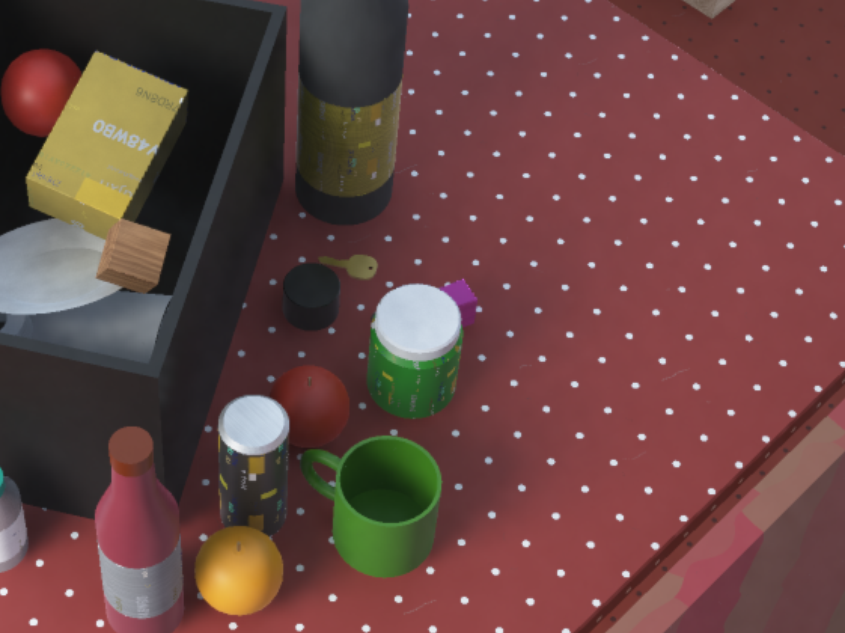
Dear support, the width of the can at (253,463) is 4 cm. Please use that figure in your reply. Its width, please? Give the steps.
True size = 4.0 cm, as given
Answer: 4.0 cm
